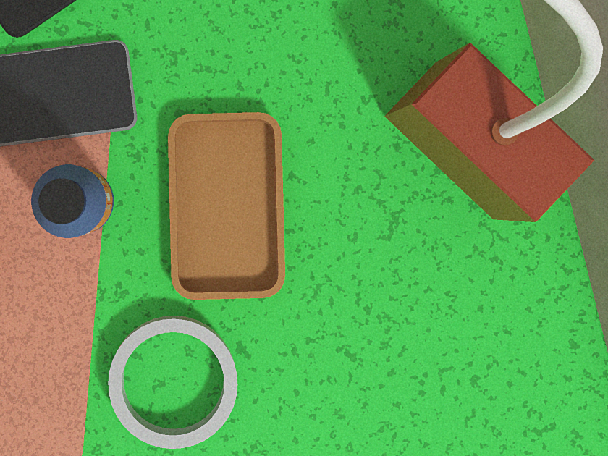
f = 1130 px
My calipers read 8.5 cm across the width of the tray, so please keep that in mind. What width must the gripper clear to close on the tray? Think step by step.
Physical span = 8.5 cm (as stated)
There's nothing to calculate: the width is 8.5 cm.
